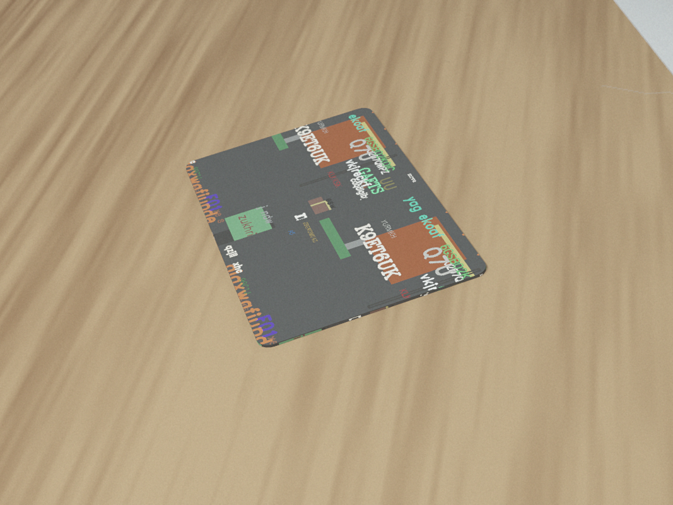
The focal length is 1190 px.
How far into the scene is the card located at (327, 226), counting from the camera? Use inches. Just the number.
11.4

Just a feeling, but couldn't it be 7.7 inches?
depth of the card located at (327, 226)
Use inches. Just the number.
11.4

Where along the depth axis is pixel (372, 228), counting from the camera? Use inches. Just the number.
11.3

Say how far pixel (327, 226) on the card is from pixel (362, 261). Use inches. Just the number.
0.7

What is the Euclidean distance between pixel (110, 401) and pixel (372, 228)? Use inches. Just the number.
3

